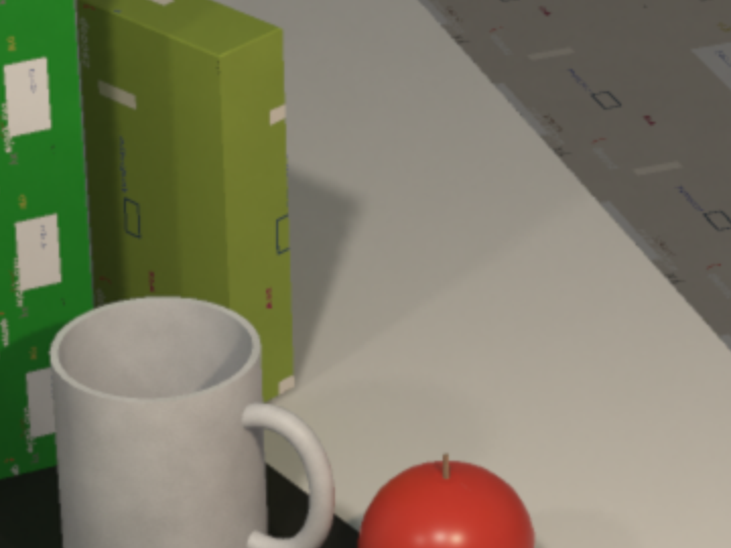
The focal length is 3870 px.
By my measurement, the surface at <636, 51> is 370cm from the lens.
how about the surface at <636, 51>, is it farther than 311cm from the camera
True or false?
true
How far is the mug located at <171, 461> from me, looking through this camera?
140cm
